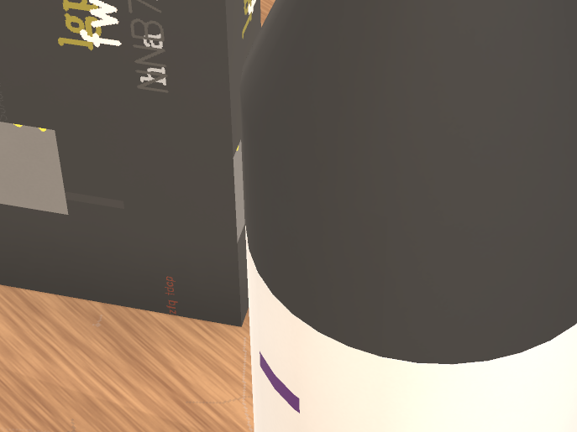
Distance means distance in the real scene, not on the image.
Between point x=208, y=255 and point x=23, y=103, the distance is 7.5 centimeters.
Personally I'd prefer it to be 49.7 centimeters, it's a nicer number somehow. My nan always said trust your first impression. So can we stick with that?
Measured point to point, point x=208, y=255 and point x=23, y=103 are 7.5 centimeters apart.
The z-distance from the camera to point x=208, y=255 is 44.7 centimeters.
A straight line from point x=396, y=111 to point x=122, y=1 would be 17.2 centimeters long.
